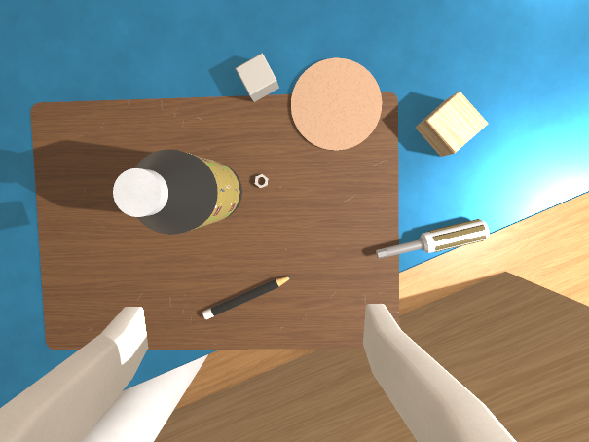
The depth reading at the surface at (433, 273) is 1.25 m.
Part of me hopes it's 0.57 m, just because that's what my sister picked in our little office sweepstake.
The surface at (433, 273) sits 1.25 m from the camera.
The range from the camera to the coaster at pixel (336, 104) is 0.41 m.
